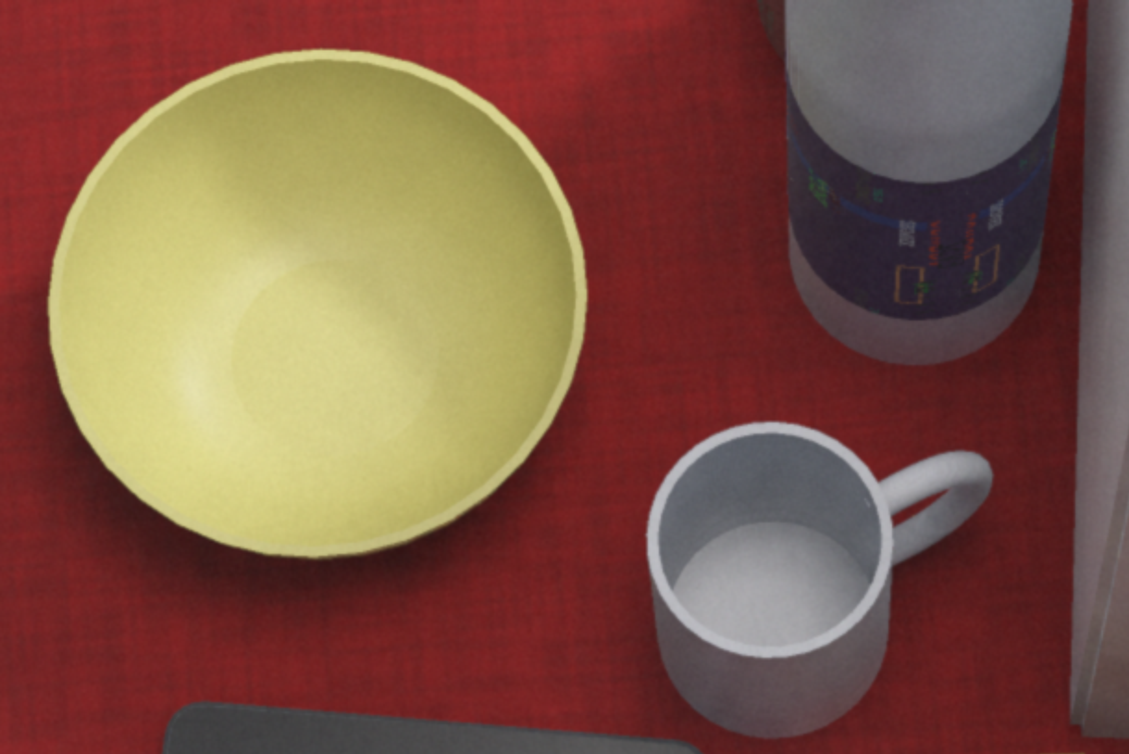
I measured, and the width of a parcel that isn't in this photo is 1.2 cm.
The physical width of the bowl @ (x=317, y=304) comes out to 15 cm.
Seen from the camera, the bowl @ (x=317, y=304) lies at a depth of 143 cm.
